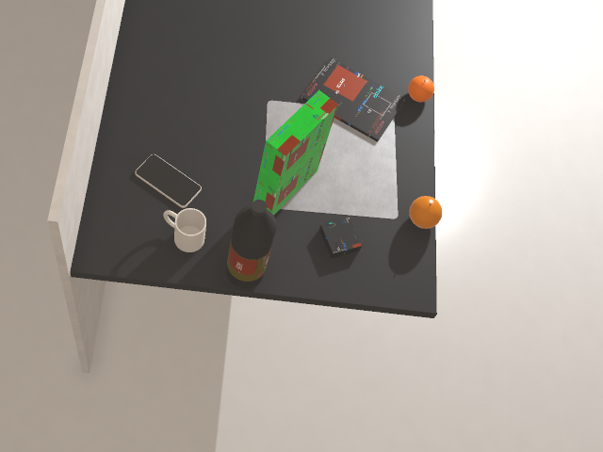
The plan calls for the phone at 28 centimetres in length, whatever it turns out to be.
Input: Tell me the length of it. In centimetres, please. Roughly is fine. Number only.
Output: 15
